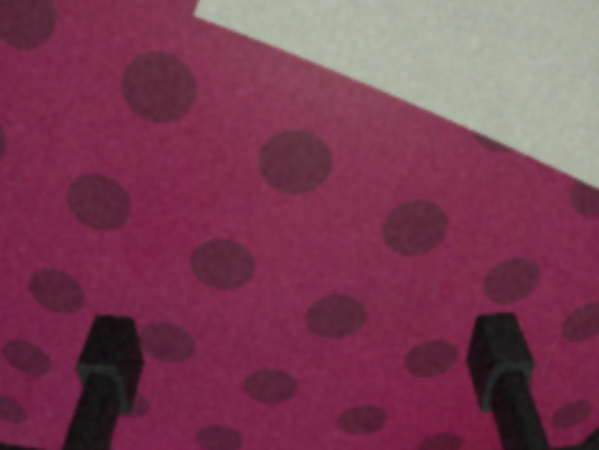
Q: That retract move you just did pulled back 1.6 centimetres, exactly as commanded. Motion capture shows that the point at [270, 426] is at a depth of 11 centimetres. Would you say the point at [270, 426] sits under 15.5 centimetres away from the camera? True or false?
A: True.
